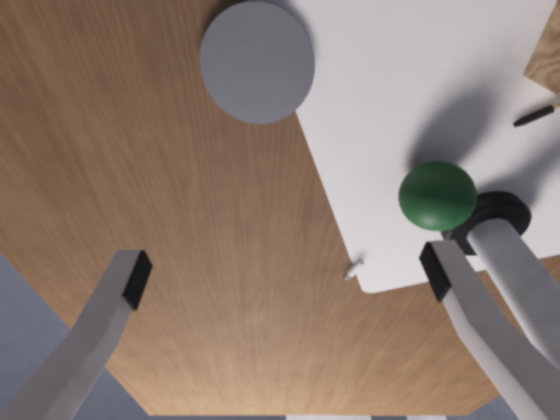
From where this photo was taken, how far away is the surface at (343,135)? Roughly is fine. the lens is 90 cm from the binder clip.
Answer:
28 cm.
